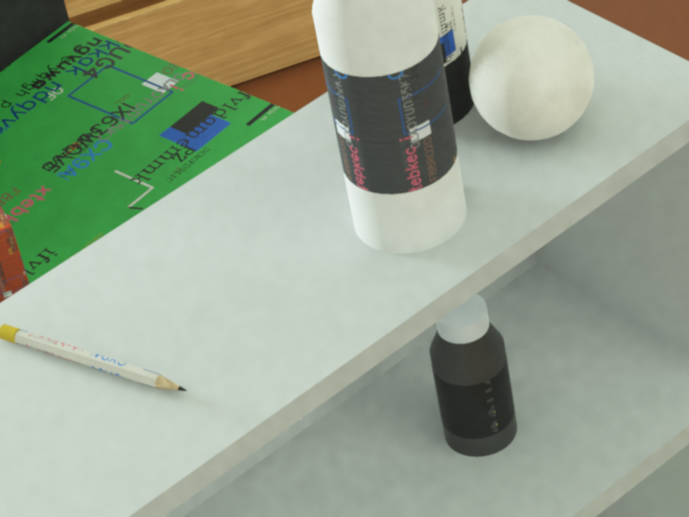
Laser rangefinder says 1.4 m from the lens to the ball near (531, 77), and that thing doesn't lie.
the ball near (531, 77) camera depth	1.4 m
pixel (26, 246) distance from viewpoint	2.19 m
